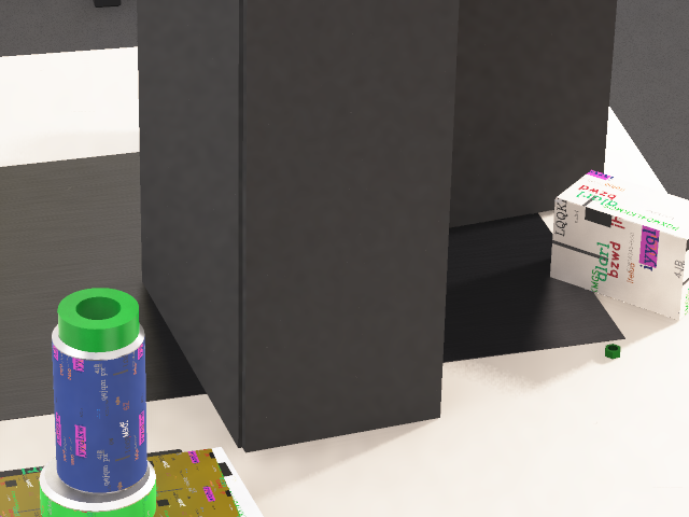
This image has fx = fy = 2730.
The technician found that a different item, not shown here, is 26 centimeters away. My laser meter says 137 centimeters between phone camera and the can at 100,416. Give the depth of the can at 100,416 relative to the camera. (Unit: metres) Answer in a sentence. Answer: The can at 100,416 sits 1.37 m from the camera.
